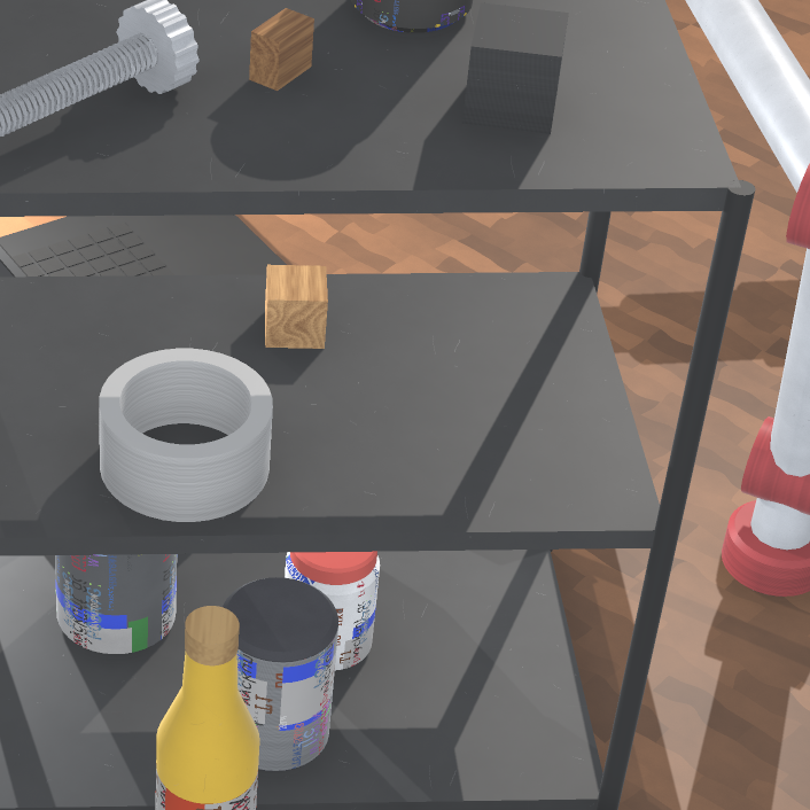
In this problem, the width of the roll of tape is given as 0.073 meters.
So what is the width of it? 0.073 meters
